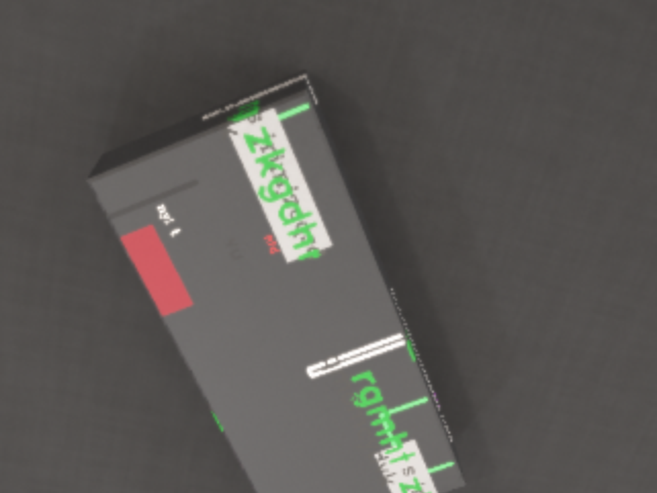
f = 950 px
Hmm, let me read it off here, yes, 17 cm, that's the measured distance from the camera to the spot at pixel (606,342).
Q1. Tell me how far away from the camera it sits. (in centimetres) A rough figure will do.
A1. From what you told me, 17 cm.

